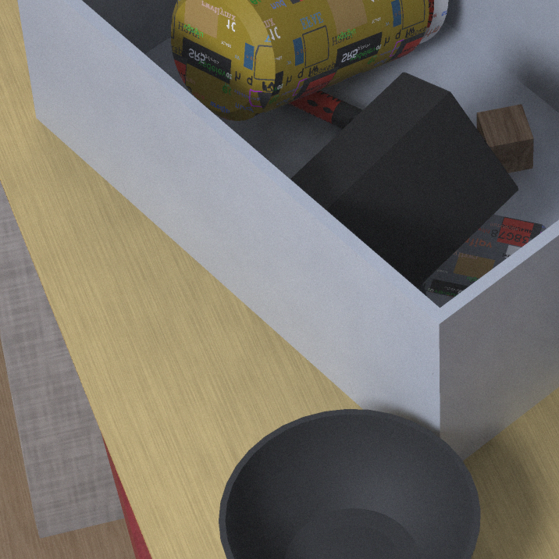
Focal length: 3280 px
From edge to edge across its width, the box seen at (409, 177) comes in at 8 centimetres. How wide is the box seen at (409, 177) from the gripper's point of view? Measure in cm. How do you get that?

Physical size ~ 8.0 cm (your figure)
There's nothing to calculate: the width is 8.0 cm.
